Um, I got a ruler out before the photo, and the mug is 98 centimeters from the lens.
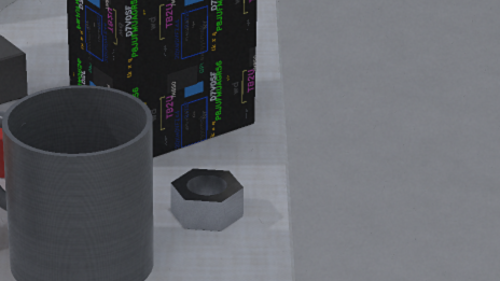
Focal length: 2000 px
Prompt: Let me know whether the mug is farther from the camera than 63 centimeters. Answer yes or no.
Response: Yes

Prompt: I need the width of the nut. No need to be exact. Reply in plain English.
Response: The span of the nut from edge to edge is 4 centimeters.

